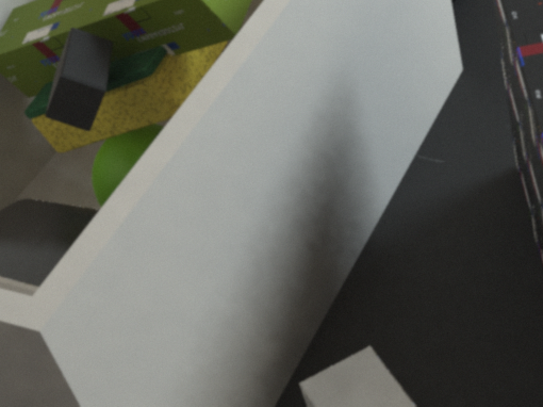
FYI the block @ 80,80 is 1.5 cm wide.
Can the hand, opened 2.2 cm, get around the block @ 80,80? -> Yes.
